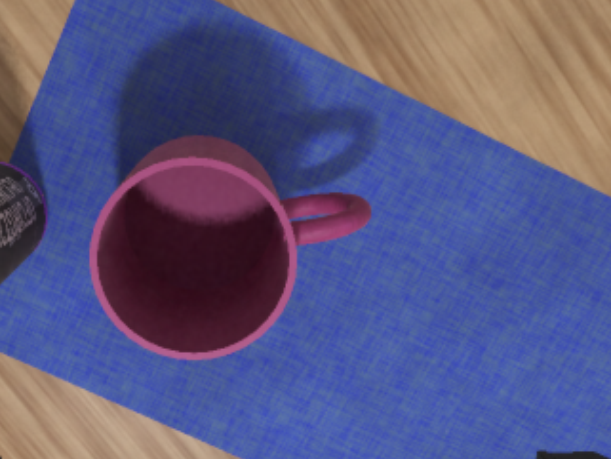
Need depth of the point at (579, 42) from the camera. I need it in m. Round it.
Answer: 0.42 m
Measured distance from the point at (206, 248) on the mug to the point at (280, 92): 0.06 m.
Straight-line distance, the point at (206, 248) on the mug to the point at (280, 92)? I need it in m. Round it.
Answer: 0.06 m
